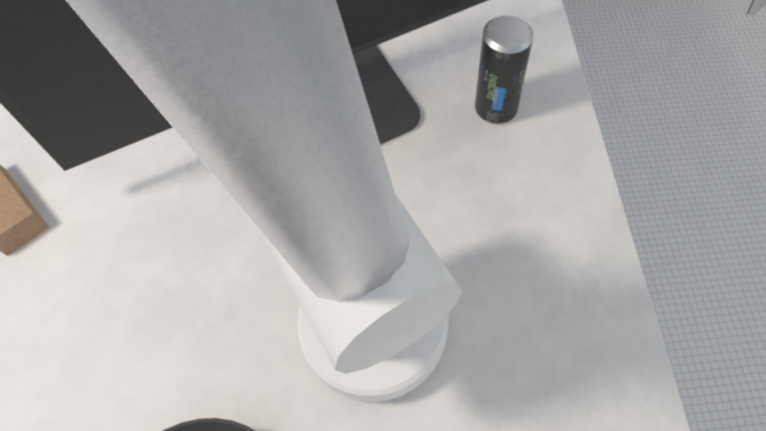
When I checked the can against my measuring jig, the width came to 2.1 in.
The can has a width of 2.1 in.
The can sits 27.2 in from the camera.
